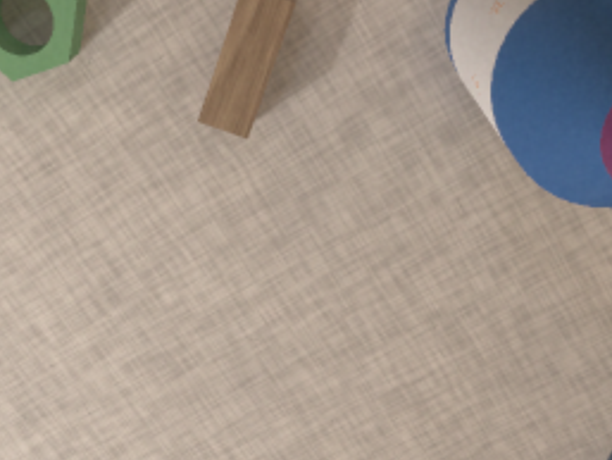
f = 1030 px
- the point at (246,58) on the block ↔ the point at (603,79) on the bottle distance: 15.4 cm
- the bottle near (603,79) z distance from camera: 24.4 cm
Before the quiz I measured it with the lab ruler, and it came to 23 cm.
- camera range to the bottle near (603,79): 23 cm
